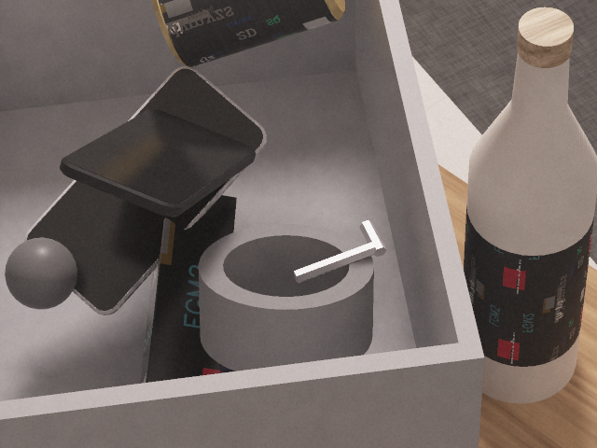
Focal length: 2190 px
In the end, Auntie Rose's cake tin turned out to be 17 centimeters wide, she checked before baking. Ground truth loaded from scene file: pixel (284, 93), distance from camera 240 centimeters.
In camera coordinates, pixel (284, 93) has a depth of 240 centimeters.
